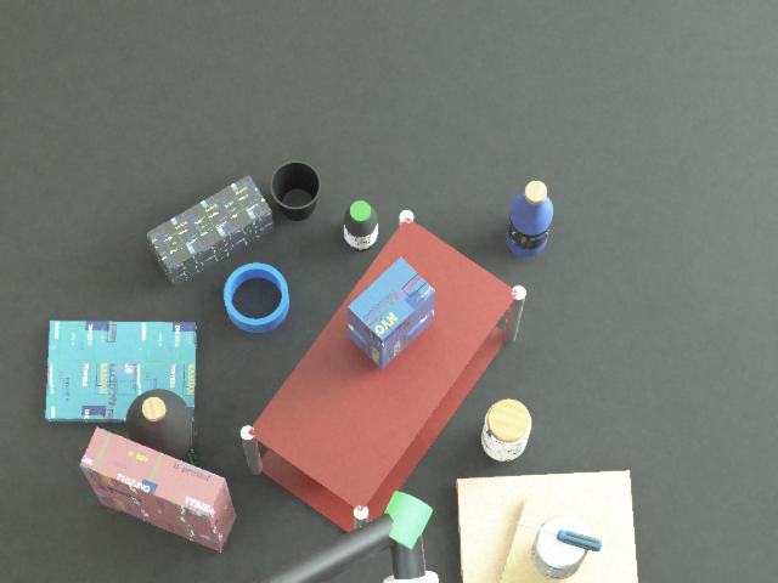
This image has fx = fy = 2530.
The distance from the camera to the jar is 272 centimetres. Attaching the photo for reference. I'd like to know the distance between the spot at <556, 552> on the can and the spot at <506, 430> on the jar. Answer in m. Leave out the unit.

0.15

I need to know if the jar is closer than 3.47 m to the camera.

Yes

